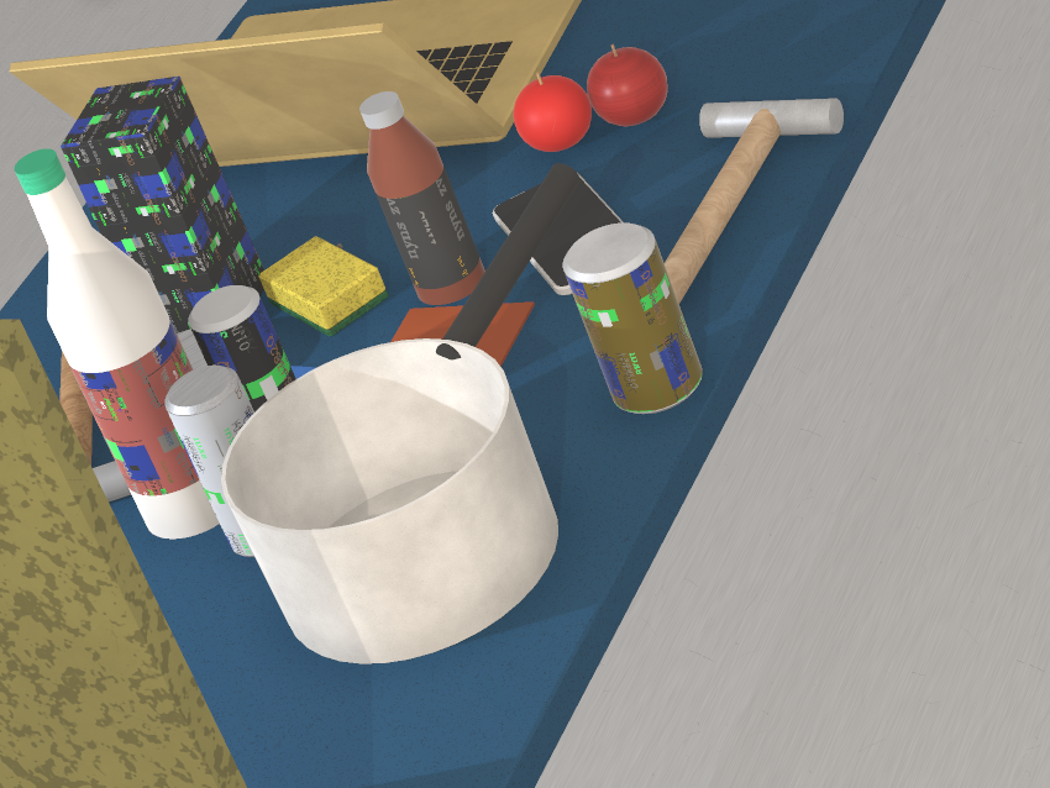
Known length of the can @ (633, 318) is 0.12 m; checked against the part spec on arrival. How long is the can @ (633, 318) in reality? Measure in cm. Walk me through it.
Real size ≈ 12.0 cm (your figure)
There's nothing to calculate: the length is 12.0 cm.
